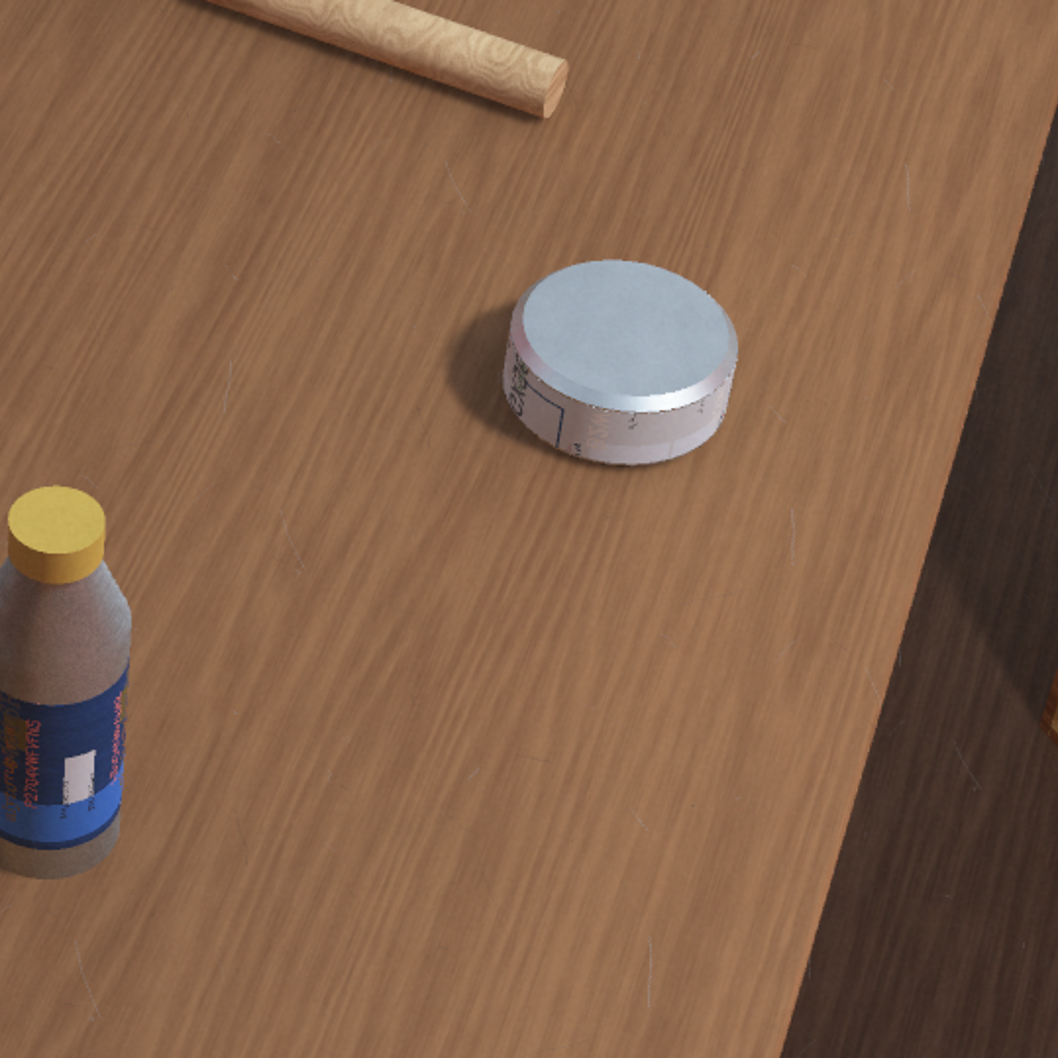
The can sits 137.5 centimeters from the camera.
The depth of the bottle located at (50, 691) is 116.9 centimeters.
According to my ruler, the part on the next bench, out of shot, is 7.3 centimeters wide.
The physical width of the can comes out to 8.3 centimeters.
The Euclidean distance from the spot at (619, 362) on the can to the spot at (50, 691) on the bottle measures 31.3 centimeters.
